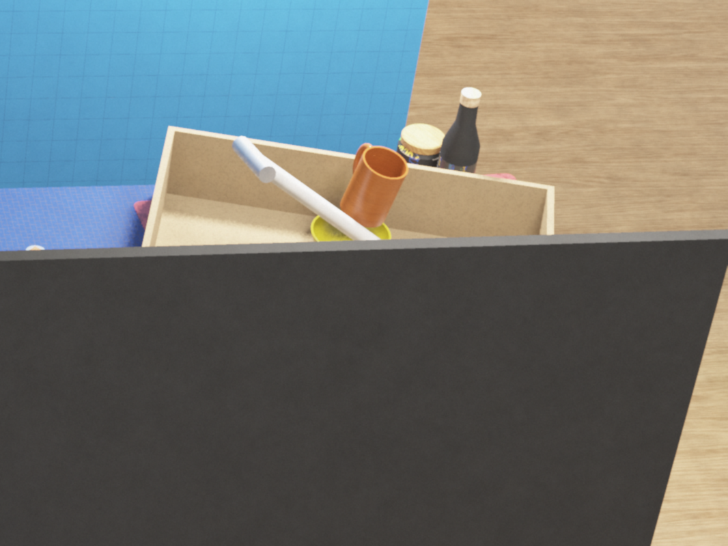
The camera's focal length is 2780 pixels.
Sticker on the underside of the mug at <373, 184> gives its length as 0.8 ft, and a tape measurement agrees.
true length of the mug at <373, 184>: 0.8 ft
